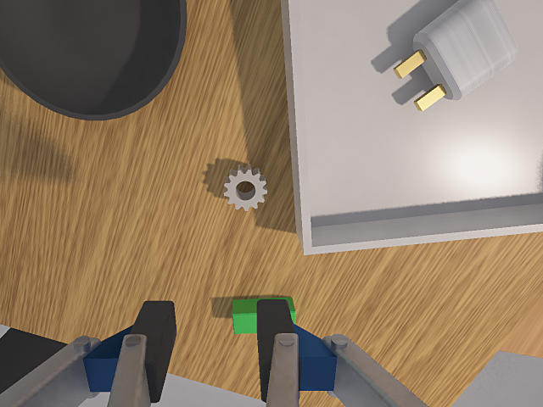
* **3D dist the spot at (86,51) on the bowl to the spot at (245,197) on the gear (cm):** 12.3
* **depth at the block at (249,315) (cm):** 22.7
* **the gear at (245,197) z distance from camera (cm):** 20.6
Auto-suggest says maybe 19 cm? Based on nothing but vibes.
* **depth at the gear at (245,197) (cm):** 20.6
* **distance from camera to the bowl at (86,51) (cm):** 17.3
